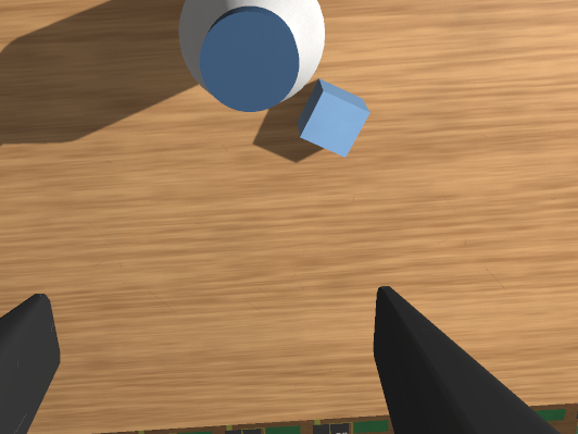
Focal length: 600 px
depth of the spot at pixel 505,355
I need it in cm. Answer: 42.7 centimeters
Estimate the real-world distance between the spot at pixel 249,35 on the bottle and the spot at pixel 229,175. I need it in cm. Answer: 18.6 centimeters
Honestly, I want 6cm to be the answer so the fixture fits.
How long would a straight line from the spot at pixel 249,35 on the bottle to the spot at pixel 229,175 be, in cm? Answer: 18.6 centimeters
